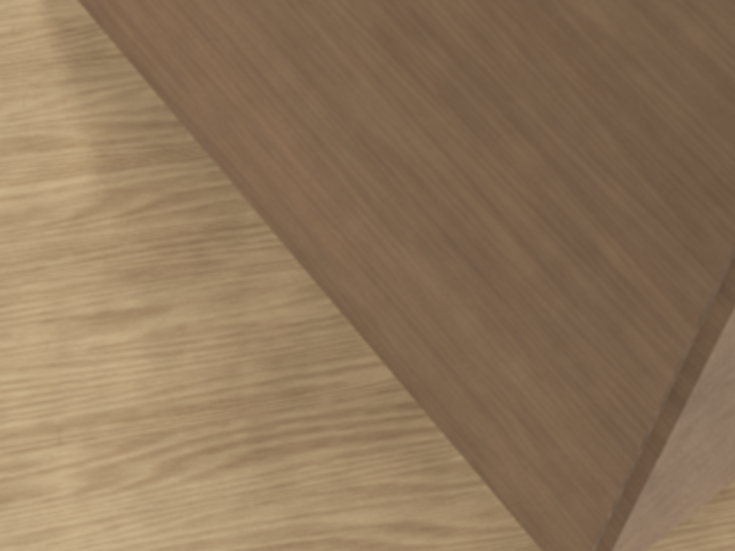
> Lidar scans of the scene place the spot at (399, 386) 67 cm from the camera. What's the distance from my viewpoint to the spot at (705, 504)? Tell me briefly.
It's 64.9 cm away.
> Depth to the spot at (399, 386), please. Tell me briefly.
According to the information above, 67 cm.
